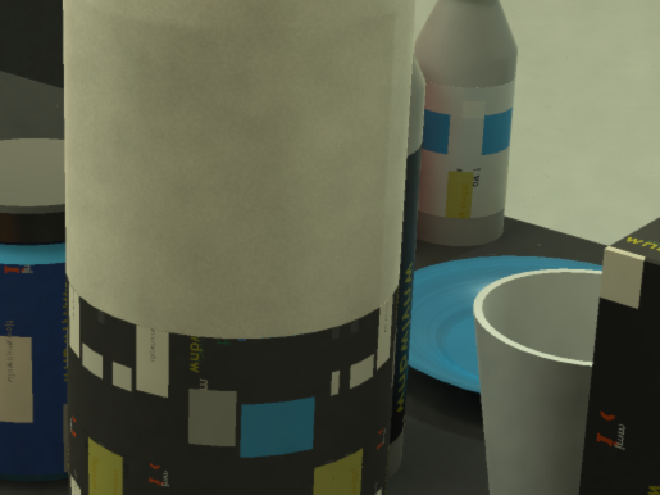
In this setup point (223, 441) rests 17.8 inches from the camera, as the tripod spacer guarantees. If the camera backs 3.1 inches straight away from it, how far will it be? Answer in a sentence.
That comes to 20.9 inches.
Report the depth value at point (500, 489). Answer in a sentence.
Point (500, 489) is at a depth of 25.7 inches.
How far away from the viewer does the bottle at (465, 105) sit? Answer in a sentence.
In camera coordinates, the bottle at (465, 105) has a depth of 34.9 inches.
